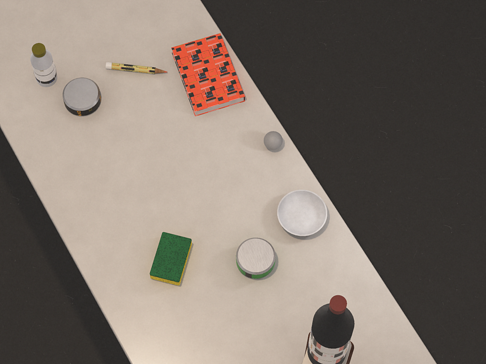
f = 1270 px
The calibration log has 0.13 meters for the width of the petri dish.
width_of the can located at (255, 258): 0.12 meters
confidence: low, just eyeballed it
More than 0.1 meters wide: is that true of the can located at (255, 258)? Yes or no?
No

